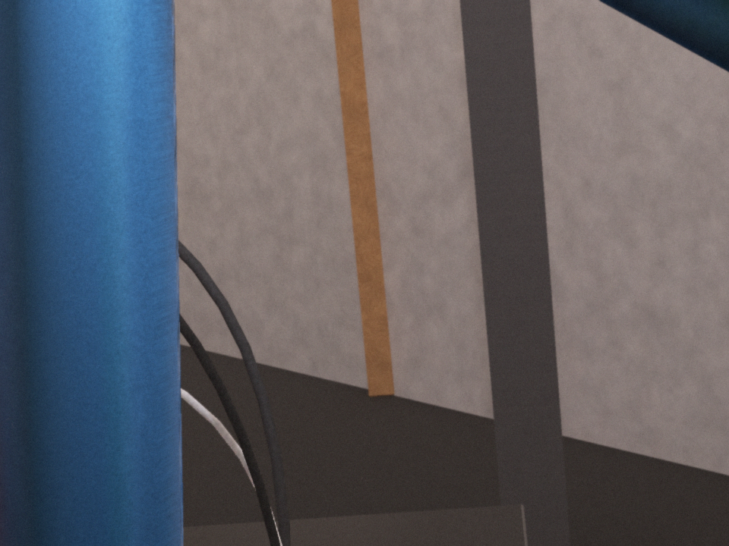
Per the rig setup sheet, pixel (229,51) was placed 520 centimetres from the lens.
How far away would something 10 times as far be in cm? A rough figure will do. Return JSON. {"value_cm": 5200}
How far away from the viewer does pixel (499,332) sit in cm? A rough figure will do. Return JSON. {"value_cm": 327}
